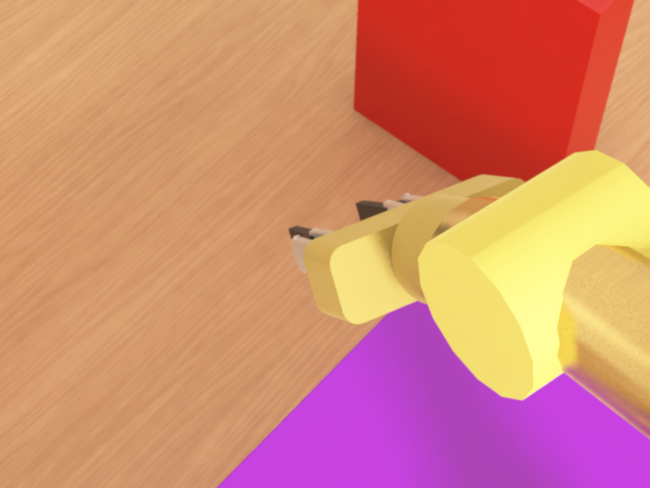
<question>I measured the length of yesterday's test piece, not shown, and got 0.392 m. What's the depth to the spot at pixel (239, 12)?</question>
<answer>Around 2.55 m</answer>
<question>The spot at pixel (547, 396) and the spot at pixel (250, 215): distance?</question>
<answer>Around 0.991 m</answer>
